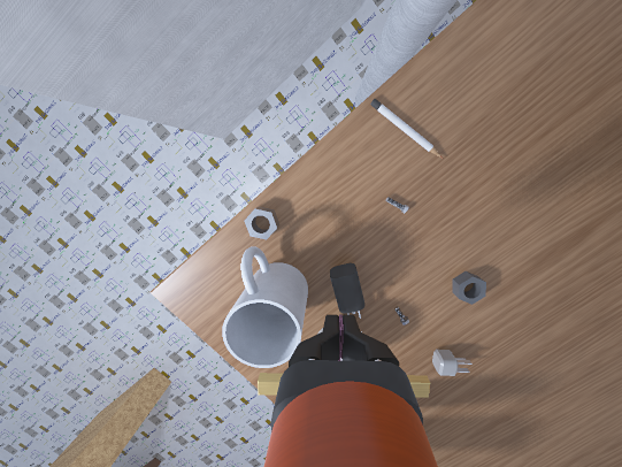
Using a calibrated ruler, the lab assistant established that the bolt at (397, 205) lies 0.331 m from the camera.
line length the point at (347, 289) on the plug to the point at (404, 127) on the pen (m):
0.213
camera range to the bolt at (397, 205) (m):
0.331
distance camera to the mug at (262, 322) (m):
0.363
